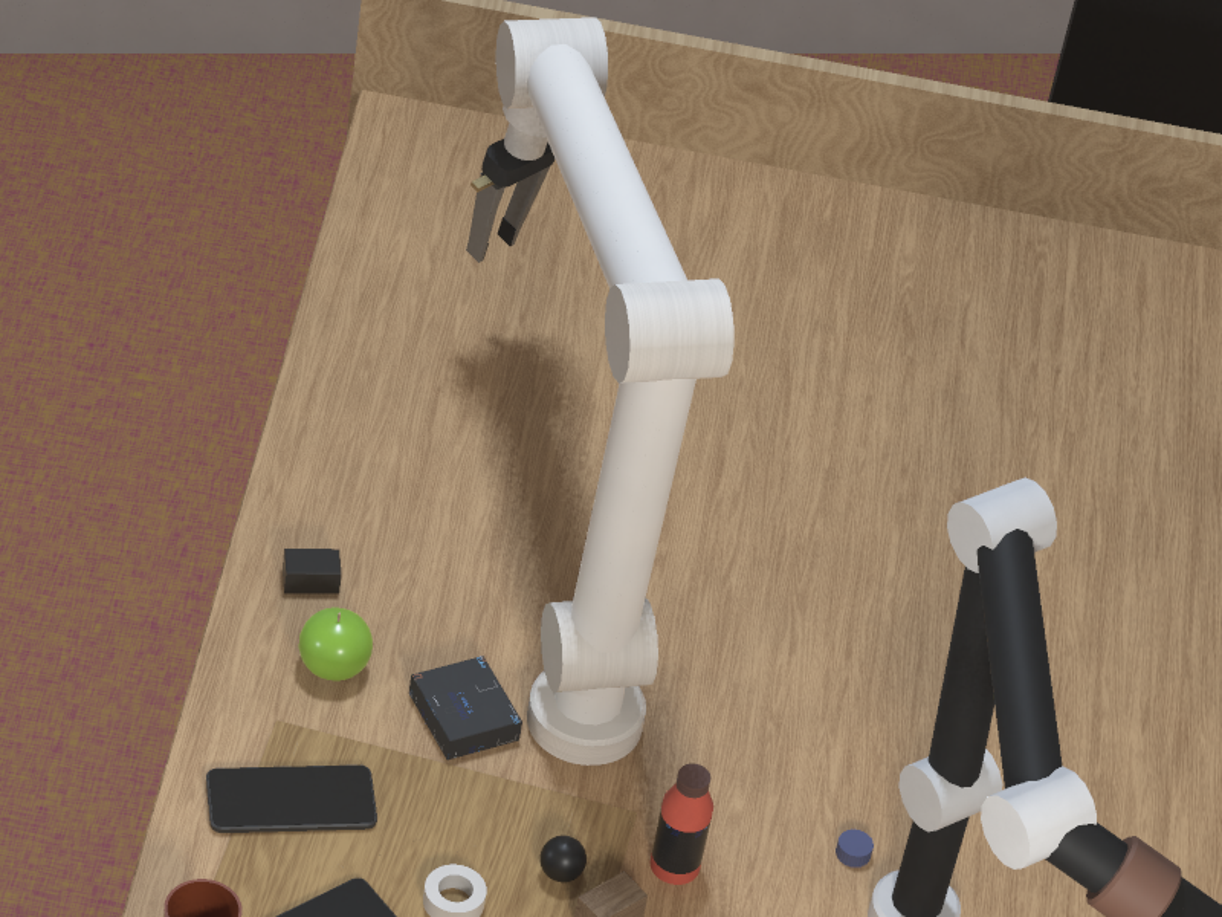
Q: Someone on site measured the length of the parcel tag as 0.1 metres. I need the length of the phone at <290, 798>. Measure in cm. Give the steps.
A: Distance from the camera ≈ 362.2 cm
Endpoints: (208, 800), (373, 797)
Apparent span = √((373 - 208)² + (800 - 797)²) = 165 px
Focal length ≈ 3950 px
Physical span = distance from the camera · apparent span / focal length = 362.2 · 165 / 3950 = 15.1 cm
